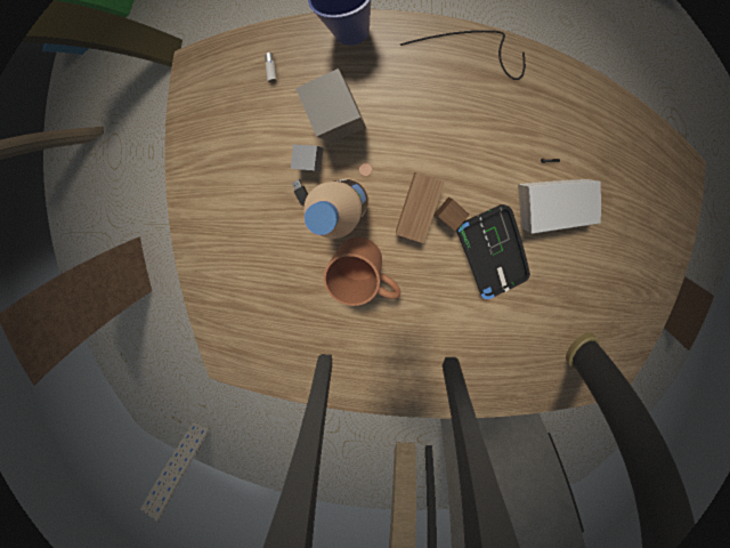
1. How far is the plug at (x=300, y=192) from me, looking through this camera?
0.36 metres.
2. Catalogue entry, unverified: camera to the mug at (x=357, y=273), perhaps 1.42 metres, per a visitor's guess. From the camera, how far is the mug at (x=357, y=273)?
0.4 metres.
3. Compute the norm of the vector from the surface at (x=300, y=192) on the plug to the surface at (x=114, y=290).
1.85 metres.
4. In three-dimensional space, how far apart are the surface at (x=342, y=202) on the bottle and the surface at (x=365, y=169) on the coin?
0.13 metres.
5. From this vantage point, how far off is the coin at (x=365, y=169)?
0.34 metres.
